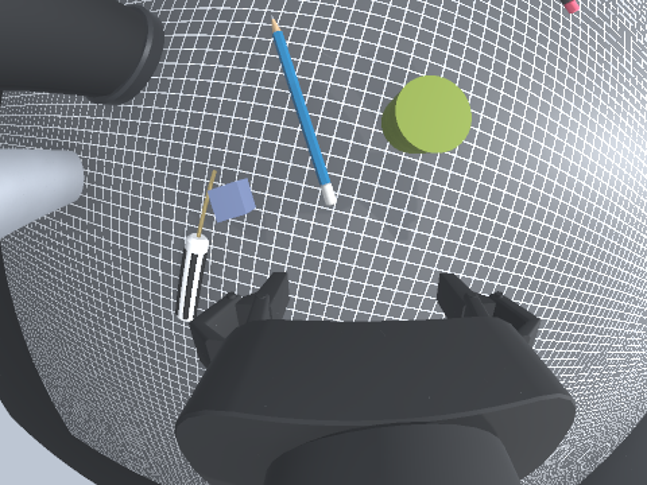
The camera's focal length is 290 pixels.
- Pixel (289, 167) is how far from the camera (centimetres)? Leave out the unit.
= 19.6
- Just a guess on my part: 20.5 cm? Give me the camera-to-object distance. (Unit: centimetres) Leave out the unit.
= 19.6
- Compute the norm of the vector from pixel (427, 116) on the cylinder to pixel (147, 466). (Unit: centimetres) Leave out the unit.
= 67.7
